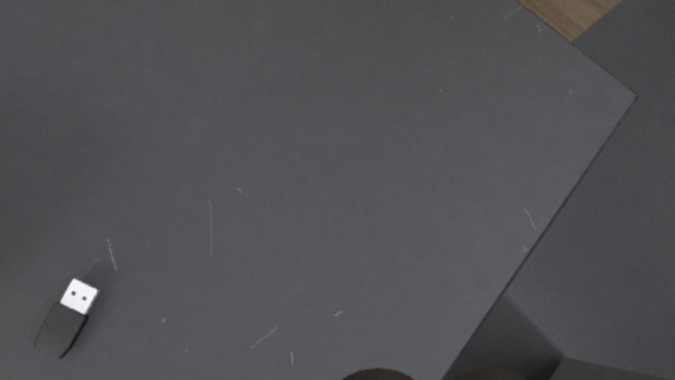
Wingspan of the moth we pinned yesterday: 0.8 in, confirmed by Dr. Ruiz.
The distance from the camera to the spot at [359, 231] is 13.4 in.
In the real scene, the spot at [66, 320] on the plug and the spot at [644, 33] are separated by 46.6 in, point to point.
